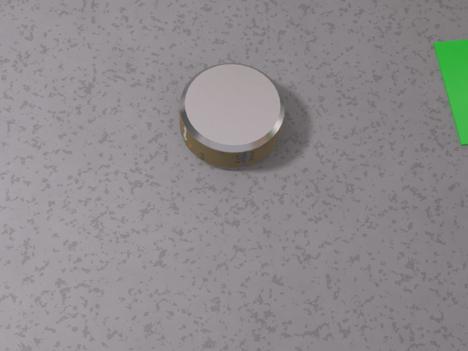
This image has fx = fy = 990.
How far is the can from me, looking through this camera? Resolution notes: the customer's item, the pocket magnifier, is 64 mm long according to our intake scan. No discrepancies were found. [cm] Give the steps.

Physical size ≈ 8.4 cm
Endpoints: (179, 115), (284, 115)
Size in pixels = 284 - 179 = 105 px
Distance from the camera = focal length * physical size / size in pixels = 990 * 8.4 / 105 = 79.2 cm
